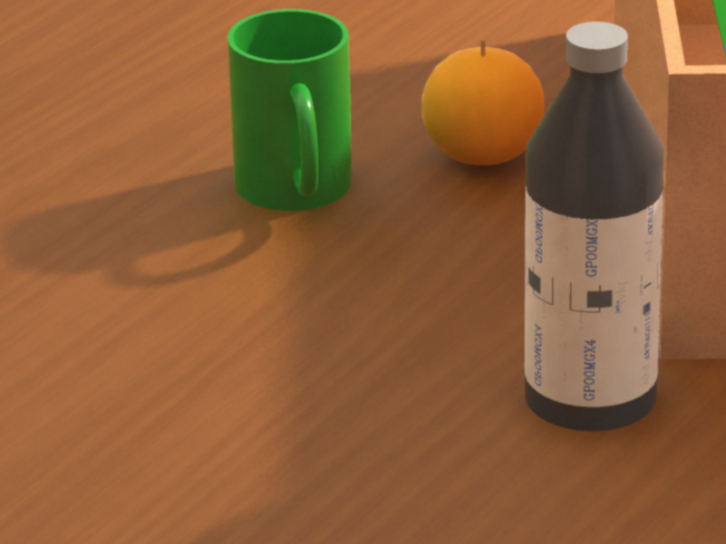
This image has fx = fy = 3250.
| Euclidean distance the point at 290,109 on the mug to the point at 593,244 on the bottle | 0.9 feet. |
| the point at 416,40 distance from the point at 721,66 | 1.4 feet. |
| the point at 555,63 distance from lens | 6.6 feet. |
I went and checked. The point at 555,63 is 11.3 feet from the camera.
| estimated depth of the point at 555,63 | 11.3 feet. |
